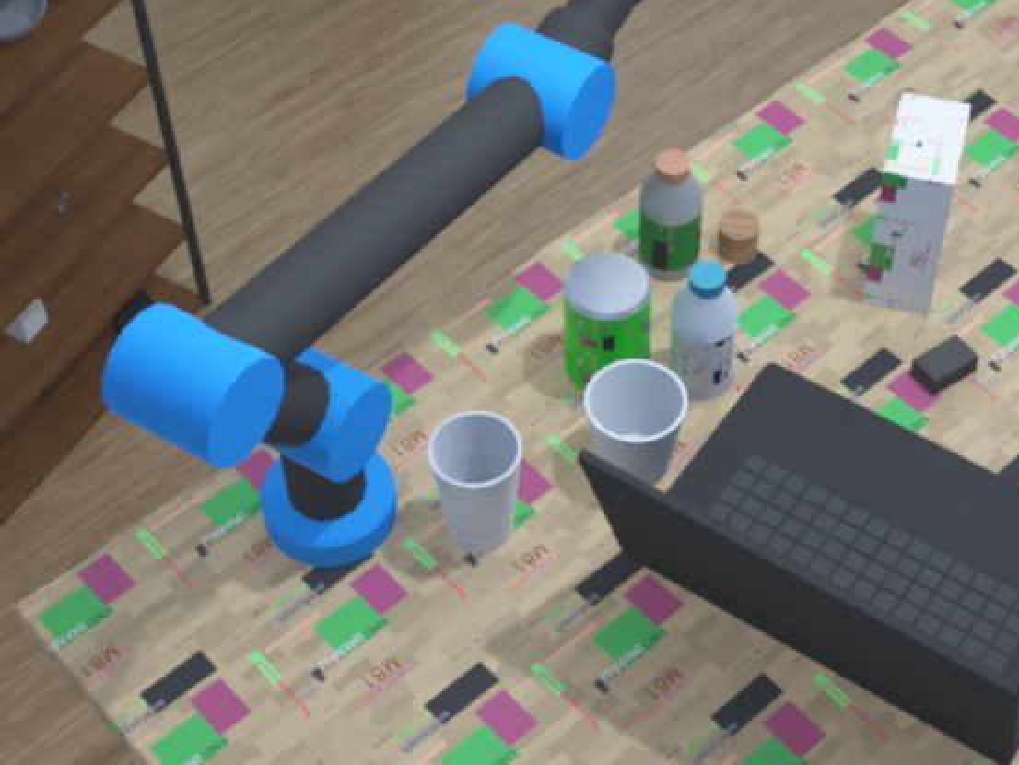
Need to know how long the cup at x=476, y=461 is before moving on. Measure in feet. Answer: 0.4 ft.
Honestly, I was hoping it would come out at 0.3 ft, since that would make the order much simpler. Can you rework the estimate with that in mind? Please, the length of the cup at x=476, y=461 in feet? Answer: 0.4 ft.
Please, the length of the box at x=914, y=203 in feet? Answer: 0.6 ft.
